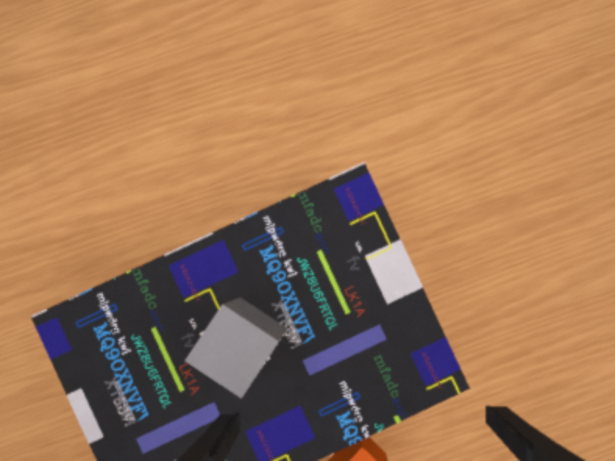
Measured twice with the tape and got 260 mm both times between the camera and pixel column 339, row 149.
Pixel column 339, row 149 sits 260 mm from the camera.
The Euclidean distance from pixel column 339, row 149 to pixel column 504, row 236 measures 135 mm.
